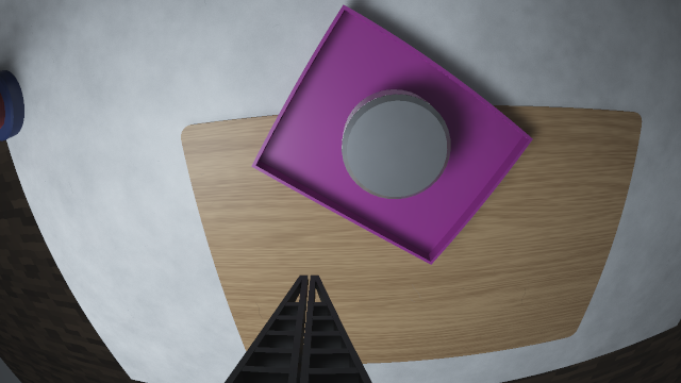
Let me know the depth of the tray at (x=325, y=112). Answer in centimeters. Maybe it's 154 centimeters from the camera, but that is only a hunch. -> 27.9
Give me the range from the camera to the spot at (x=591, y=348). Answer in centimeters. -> 41.5
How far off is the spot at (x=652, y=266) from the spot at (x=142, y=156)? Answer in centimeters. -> 67.6
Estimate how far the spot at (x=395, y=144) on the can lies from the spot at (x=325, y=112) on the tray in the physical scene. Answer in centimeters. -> 6.8
